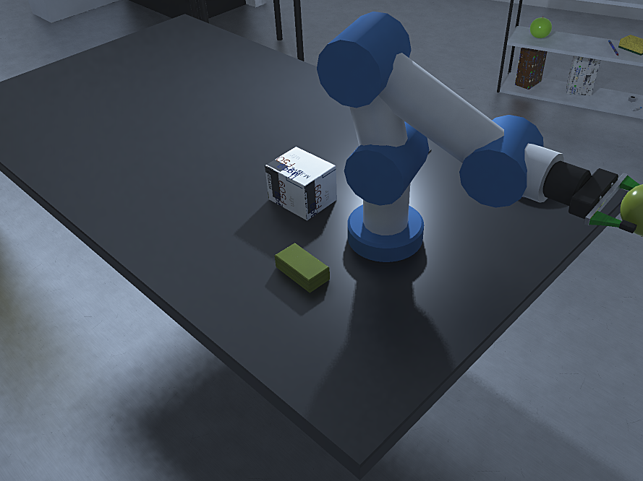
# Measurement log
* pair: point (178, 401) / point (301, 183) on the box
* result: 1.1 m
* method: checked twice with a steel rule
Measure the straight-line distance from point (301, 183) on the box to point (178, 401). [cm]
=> 110
